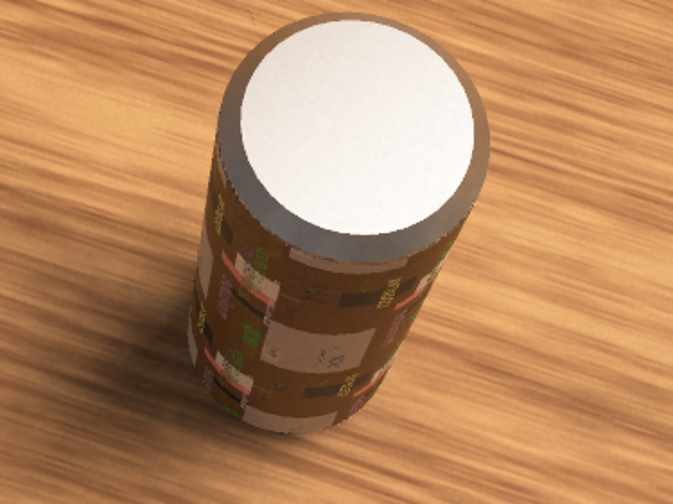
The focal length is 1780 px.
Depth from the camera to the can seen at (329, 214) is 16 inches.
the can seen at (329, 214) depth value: 16 inches
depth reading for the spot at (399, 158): 16.3 inches
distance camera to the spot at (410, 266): 16.5 inches
